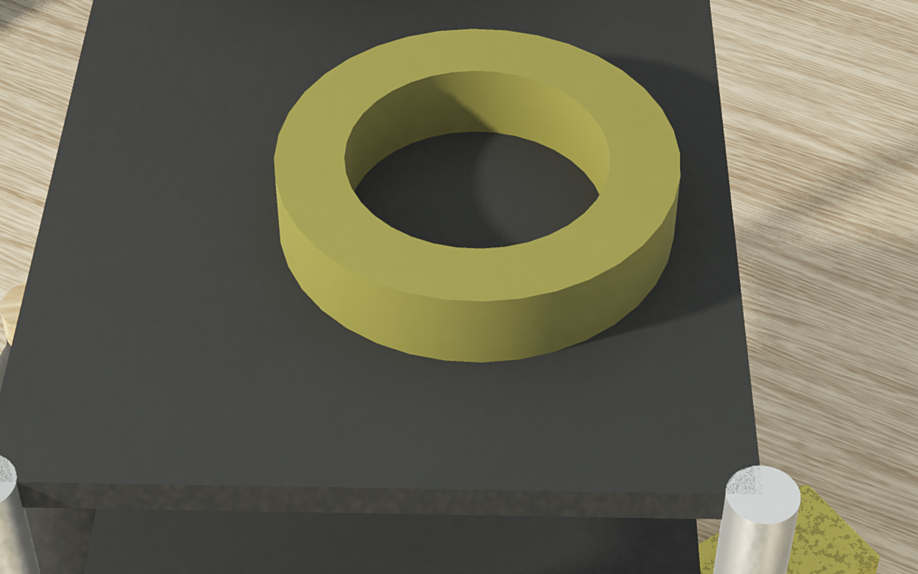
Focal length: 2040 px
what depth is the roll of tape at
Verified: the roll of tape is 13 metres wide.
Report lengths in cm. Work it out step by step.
13 metres can't be right, so I'll go by the picture.
Actual size ~ 11.2 cm
Edges: (277, 195), (678, 195)
Size in pixels = 678 - 277 = 401 px
Depth = focal length * actual size / size in pixels = 2040 * 11.2 / 401 = 57.0 cm
